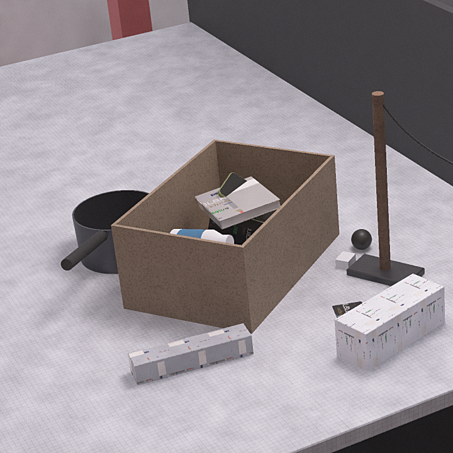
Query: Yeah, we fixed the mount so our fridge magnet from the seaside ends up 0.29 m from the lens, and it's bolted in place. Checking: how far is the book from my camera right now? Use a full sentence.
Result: The range from the camera to the book is 2.39 m.
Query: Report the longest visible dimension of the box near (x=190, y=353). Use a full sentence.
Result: The overall length of the box near (x=190, y=353) works out to 0.21 m.
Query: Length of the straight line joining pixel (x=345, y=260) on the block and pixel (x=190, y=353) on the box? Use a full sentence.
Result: In the real scene, pixel (x=345, y=260) on the block and pixel (x=190, y=353) on the box are separated by 0.4 m, point to point.
